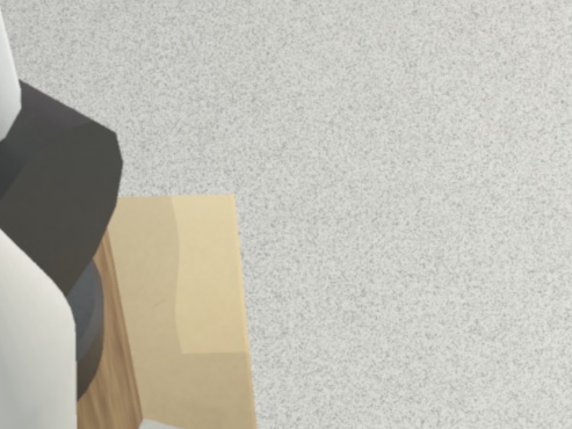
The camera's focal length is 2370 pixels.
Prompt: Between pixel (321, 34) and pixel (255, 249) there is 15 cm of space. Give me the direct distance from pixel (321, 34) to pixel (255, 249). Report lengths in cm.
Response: No need to estimate: it's 15 cm.

